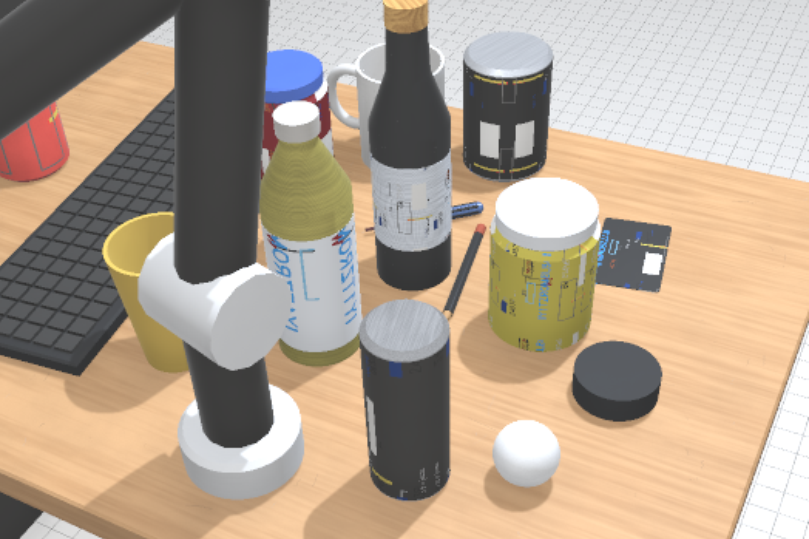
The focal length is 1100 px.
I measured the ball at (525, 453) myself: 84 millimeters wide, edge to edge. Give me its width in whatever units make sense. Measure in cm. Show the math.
Actual size ≈ 8.4 cm (from the question)
No estimate is needed, so the answer is 8.4 cm.
